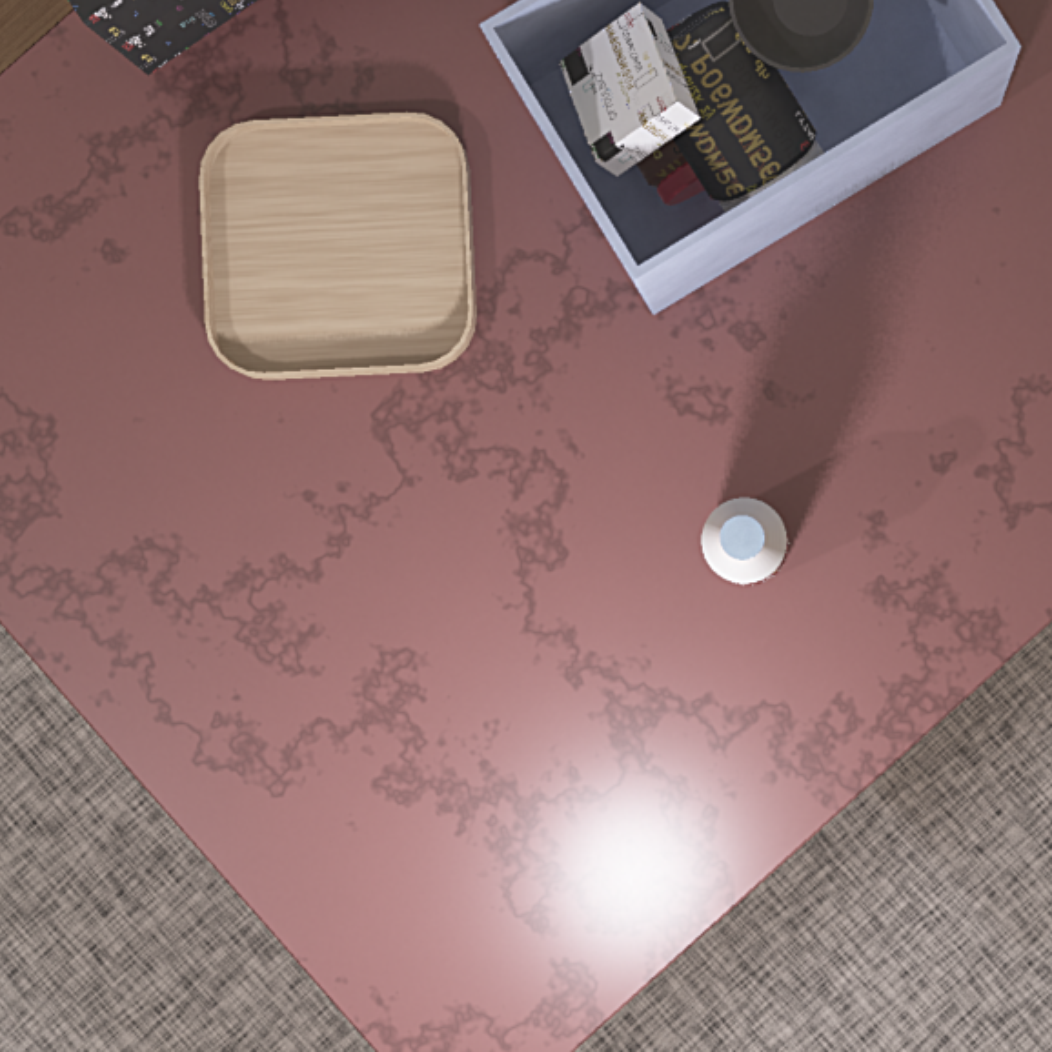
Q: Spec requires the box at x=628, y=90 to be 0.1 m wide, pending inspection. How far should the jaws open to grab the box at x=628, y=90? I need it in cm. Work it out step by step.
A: Depth ~ 194.6 cm
Opposite edges: (578, 109), (680, 69)
Span in pixels = sqrt((680 - 578)**2 + (109 - 69)**2) = 110 px
Focal length ~ 2890 px
Real span = depth * span in pixels / focal length = 194.6 * 110 / 2890 = 7.4 cm
